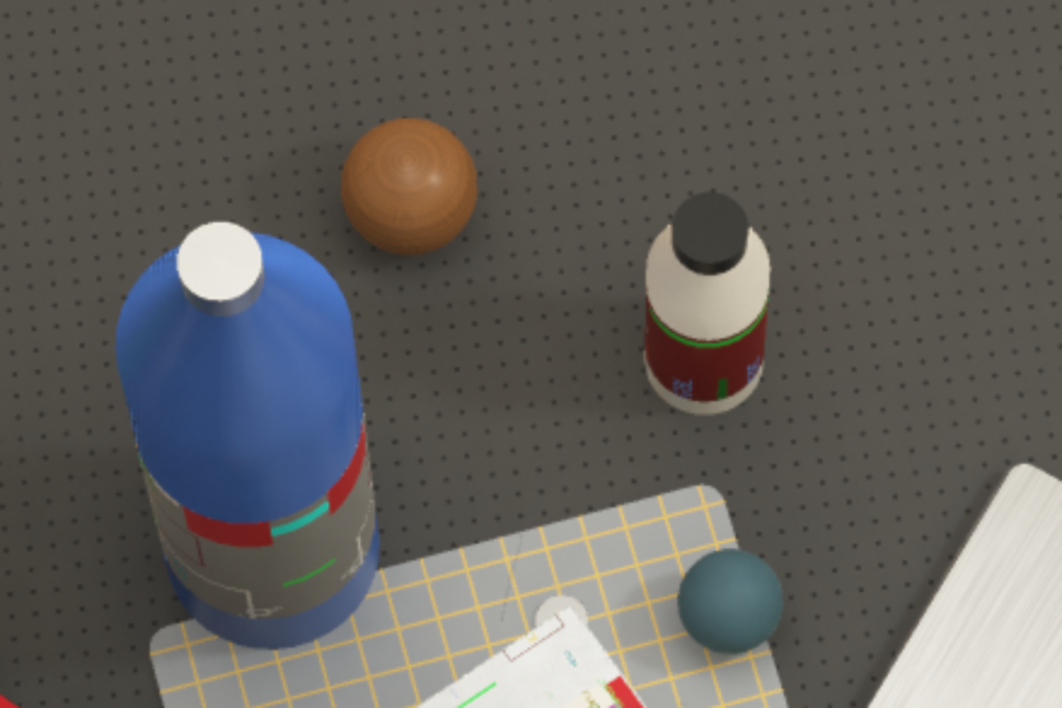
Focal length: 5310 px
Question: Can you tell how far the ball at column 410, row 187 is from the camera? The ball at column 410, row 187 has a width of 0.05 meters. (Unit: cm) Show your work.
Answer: True size ≈ 5.0 cm, as given
Opposite edges: (342, 187), (475, 187)
Apparent size = 475 - 342 = 133 px
Depth = focal length × true size / apparent size = 5310 × 5.0 / 133 = 199.6 cm
